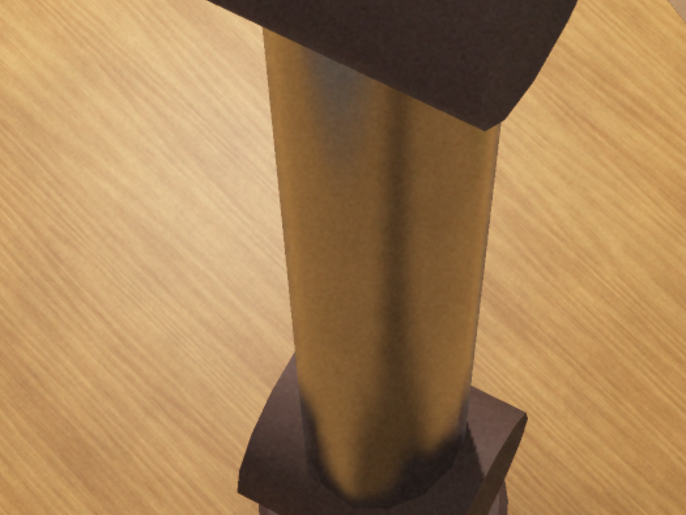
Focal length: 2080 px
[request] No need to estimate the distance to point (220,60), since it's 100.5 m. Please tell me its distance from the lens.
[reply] About 100.5 cm, going by the photo. Is 100.5 m a typo?
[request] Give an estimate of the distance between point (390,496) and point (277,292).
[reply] approximately 20.7 cm
